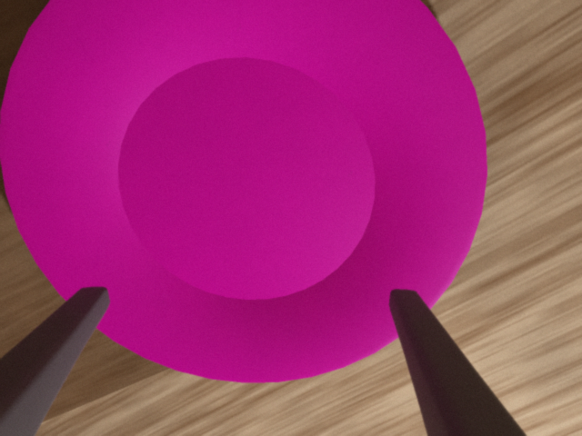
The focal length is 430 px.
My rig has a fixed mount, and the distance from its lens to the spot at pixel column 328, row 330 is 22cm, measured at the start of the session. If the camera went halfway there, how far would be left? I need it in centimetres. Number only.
11

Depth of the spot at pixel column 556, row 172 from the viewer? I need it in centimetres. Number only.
19.7

